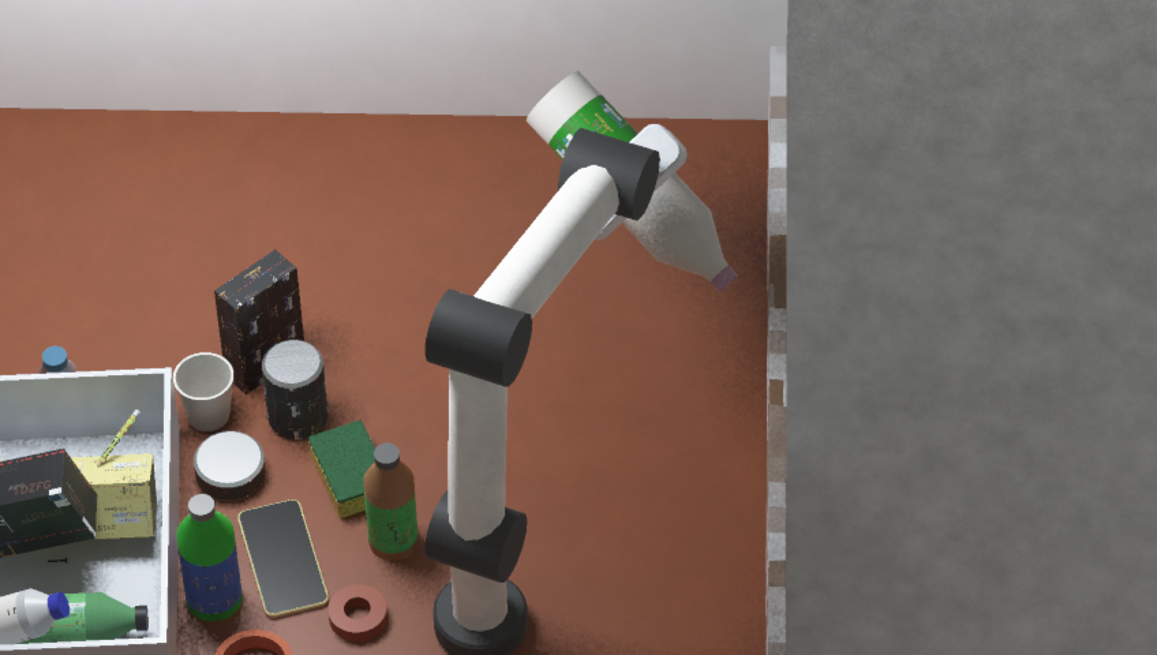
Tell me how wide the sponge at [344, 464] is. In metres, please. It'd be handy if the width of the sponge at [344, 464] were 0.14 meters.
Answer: 0.07
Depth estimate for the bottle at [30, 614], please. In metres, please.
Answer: 4.72
